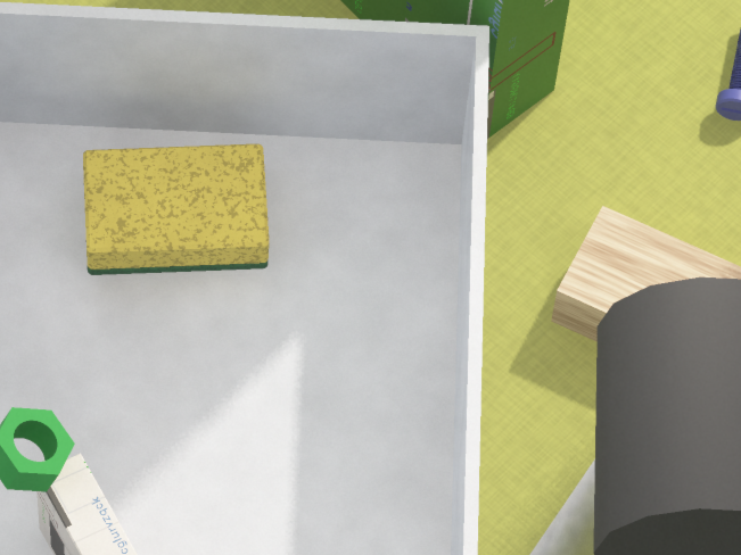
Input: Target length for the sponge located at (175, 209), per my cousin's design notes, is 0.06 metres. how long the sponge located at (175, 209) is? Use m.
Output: 0.1
